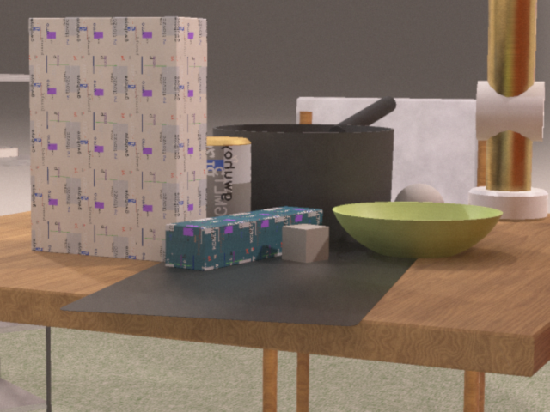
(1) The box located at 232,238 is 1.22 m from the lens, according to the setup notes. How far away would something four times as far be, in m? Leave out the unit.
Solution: 4.88
